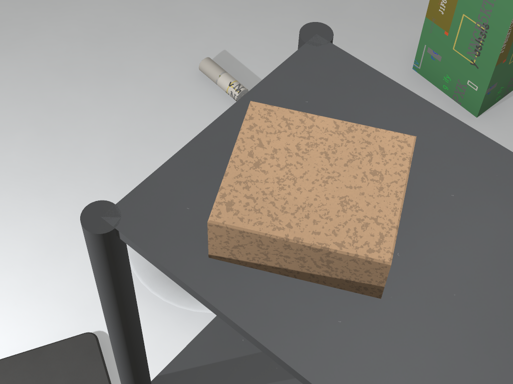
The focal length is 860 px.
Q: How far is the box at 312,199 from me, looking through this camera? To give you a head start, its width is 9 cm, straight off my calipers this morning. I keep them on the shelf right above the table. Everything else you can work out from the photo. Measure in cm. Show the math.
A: True span ≈ 9.0 cm (from the question)
Endpoints: (224, 176), (400, 217)
Apparent span = √((400 - 224)² + (217 - 176)²) = 181 px
Depth = focal length · true span / apparent span = 860 · 9.0 / 181 = 42.8 cm
